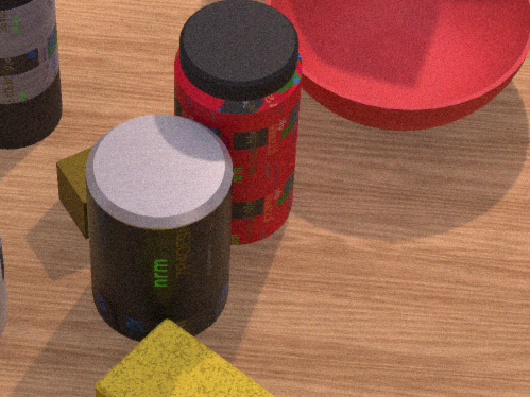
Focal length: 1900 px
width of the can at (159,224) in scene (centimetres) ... 7.2
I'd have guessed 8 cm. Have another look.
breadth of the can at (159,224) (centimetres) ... 7.2
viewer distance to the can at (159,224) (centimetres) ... 93.2
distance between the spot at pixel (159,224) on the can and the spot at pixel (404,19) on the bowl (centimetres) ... 29.5
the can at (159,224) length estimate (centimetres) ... 11.1
